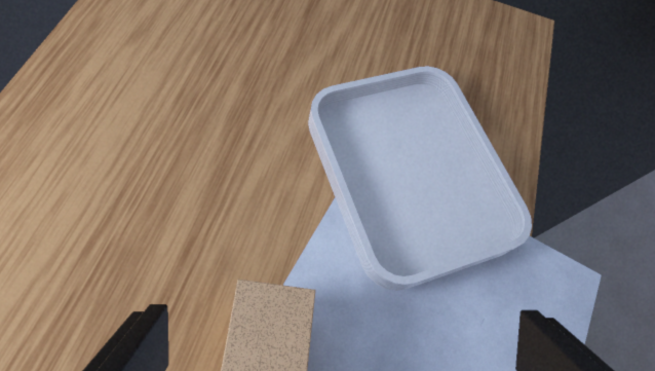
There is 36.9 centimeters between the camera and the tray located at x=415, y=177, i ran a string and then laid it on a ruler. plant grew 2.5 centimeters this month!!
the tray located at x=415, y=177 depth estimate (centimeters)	36.9
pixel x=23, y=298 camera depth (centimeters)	29.5
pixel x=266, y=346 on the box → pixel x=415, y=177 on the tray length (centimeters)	18.1
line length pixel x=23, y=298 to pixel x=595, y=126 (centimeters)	112.8
